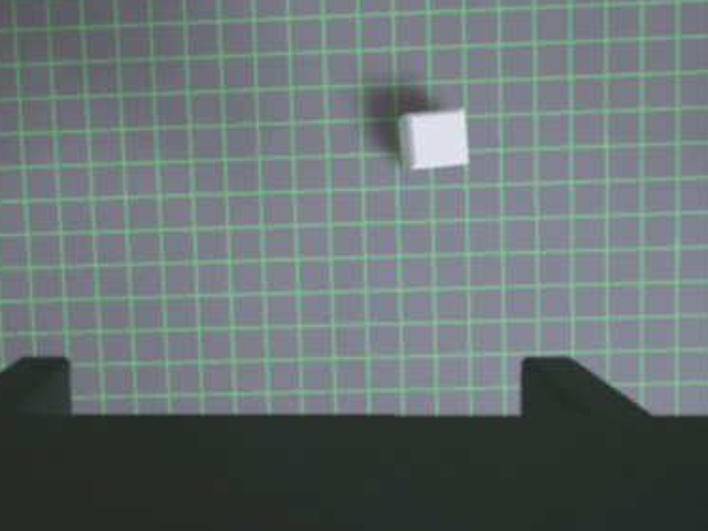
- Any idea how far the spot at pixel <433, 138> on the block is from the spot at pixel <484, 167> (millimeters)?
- They're about 30 mm apart.
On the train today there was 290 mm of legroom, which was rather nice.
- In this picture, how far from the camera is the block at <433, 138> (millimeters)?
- About 170 mm from the camera.
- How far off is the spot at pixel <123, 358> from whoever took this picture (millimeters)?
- Somewhere near 192 mm.
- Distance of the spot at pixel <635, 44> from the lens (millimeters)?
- I'd say 188 mm.
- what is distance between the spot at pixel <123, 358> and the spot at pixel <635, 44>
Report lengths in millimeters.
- It comes to 209 mm.
